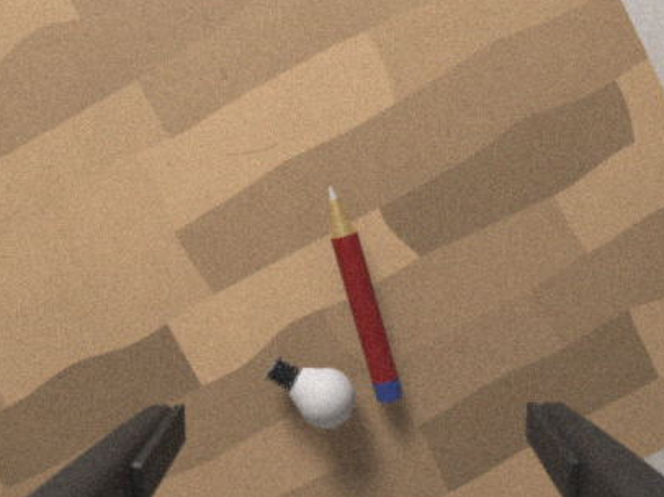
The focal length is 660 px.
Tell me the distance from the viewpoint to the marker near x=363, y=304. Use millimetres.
roughly 268 mm
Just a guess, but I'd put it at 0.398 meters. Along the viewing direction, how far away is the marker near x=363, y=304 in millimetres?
roughly 268 mm
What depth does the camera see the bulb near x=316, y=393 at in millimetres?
roughly 263 mm
